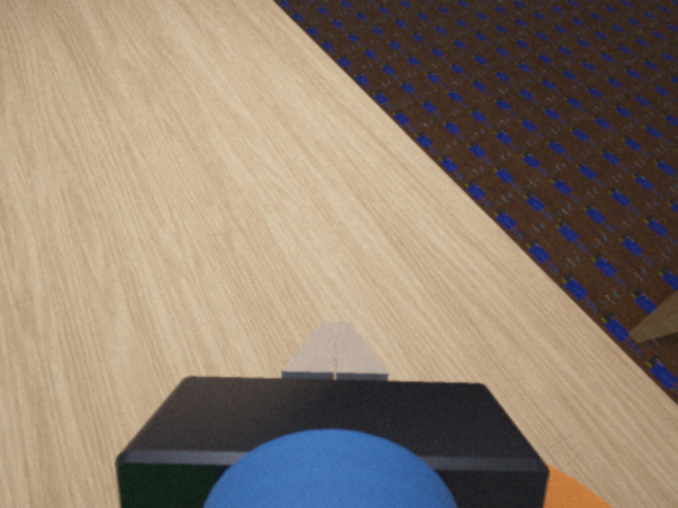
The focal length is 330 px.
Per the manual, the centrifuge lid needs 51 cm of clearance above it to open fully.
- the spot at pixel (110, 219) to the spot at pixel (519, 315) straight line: 40.4 cm
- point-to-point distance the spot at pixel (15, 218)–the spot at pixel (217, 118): 23.1 cm
